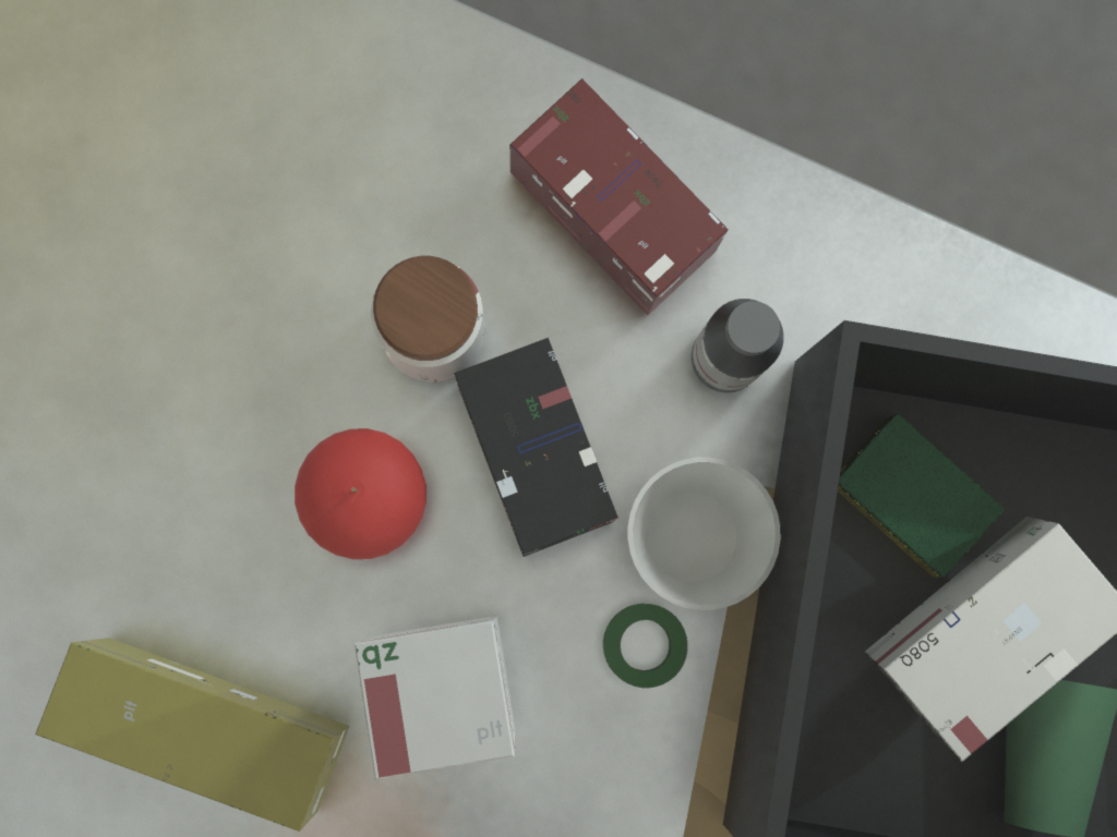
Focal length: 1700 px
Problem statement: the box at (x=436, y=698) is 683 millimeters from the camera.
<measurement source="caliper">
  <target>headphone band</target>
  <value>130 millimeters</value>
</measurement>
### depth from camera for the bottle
The depth is 754 millimeters.

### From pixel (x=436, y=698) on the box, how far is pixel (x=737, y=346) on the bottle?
Straight line: 206 millimeters.

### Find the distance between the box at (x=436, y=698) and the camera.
Depth: 683 millimeters.

